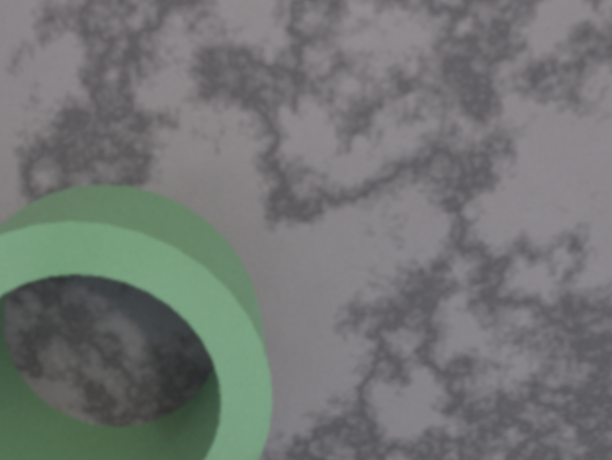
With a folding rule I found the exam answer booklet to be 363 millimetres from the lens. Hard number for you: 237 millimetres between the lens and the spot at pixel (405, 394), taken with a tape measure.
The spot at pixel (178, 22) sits 194 millimetres from the camera.
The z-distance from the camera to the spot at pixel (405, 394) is 237 millimetres.
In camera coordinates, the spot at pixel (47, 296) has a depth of 210 millimetres.
